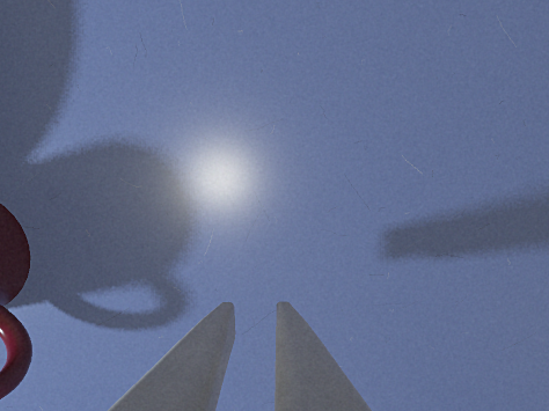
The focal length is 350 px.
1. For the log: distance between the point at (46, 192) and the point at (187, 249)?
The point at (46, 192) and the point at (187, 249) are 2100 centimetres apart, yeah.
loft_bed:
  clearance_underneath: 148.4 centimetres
Roughly 7.8 centimetres. The 2100 centimetres figure must have the wrong number or unit.
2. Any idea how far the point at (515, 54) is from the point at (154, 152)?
19 centimetres
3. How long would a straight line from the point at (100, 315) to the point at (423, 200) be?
18.7 centimetres
